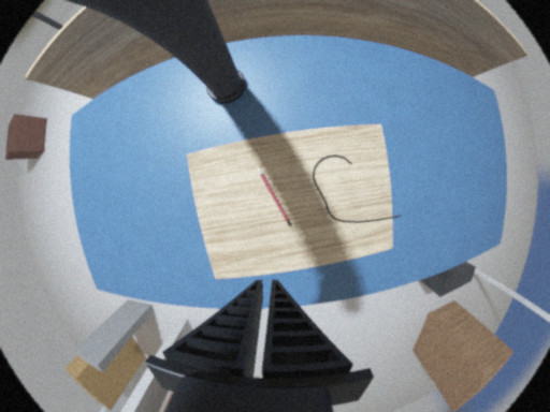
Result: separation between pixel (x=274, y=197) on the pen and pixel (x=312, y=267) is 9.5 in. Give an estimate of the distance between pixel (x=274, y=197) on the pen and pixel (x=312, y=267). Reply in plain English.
Based on your figure, 9.5 in.
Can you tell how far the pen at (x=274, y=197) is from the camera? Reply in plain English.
20.1 in.
